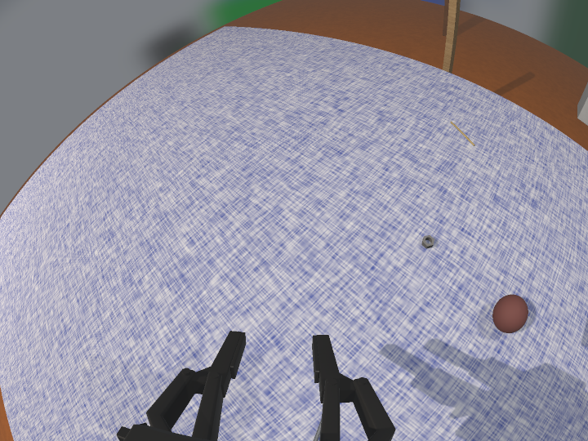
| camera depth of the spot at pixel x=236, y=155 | 16.6 in |
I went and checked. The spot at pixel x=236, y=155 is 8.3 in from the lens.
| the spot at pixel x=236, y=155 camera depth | 8.3 in |
